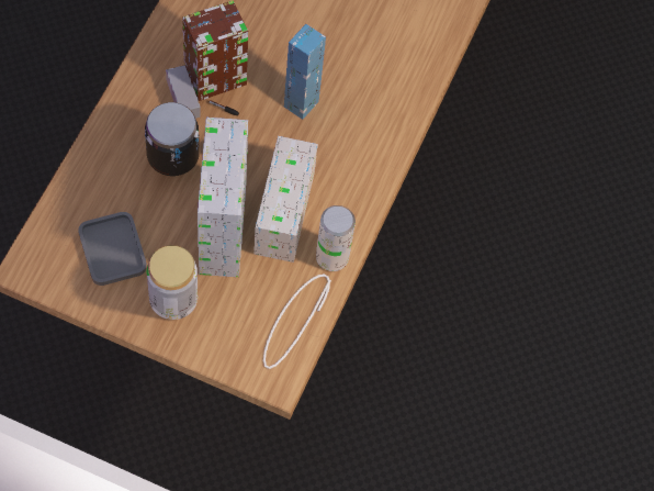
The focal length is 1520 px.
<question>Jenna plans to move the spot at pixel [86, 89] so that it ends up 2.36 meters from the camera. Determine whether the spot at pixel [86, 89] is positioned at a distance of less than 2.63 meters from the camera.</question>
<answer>No</answer>
